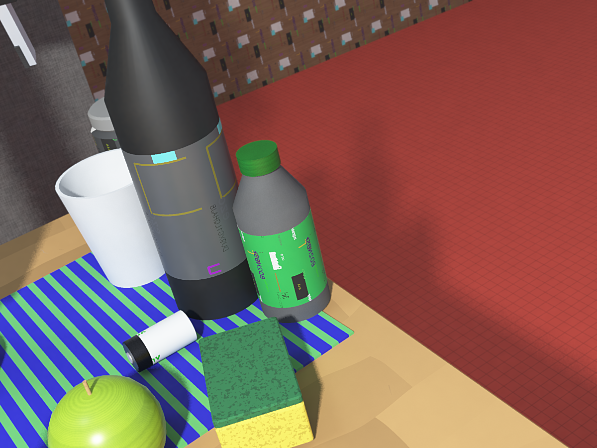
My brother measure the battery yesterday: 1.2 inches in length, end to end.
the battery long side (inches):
1.2
